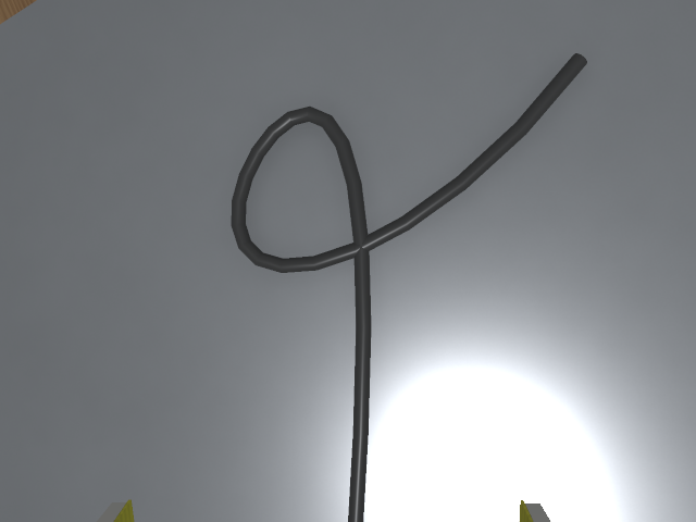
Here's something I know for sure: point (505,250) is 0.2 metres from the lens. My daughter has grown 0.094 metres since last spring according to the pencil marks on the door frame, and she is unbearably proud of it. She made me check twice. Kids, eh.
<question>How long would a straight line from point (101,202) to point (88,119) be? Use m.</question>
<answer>0.041</answer>
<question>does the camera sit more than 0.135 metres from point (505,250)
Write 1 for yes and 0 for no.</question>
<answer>1</answer>
